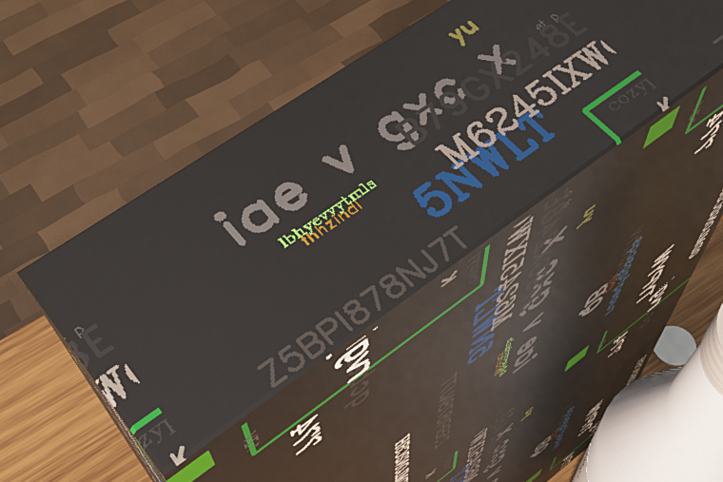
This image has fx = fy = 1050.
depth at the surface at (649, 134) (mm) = 232
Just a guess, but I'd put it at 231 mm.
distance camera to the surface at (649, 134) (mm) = 232
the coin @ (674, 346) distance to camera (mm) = 515
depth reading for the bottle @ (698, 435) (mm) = 300
